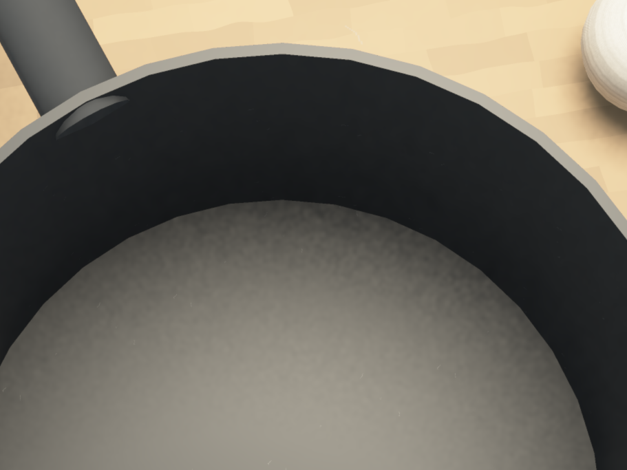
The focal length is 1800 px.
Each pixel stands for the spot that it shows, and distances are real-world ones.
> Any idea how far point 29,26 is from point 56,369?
13 centimeters.
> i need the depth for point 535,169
45.7 centimeters.
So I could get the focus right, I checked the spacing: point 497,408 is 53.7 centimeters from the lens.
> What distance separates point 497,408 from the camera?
53.7 centimeters.
